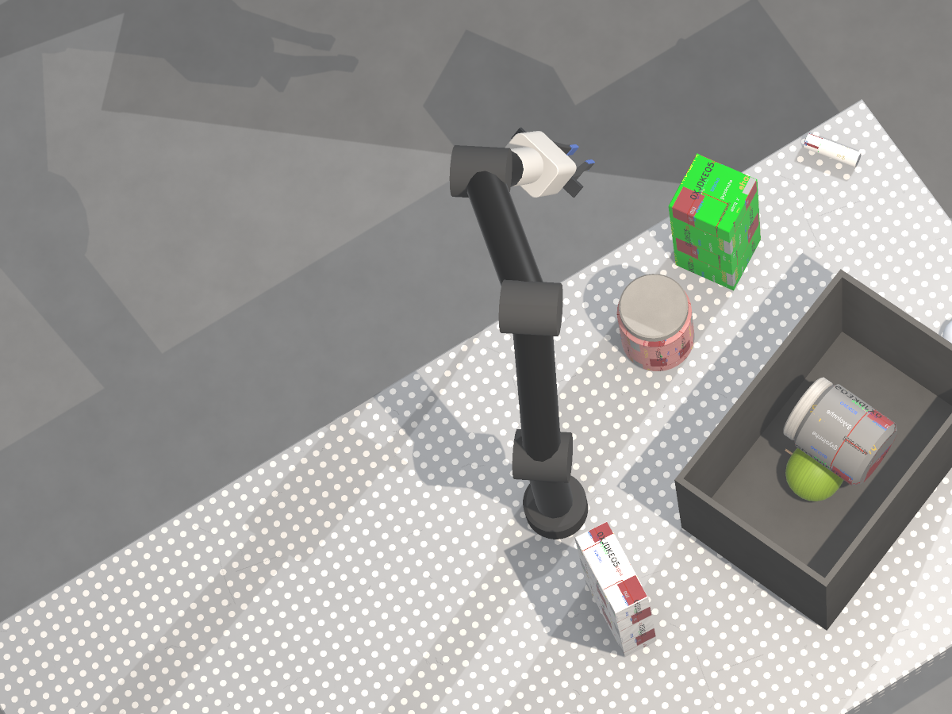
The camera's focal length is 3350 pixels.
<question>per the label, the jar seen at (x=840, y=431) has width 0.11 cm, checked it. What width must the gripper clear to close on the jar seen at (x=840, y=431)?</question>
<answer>0.11 cm can't be right. It looks like about 0.11 meters.</answer>
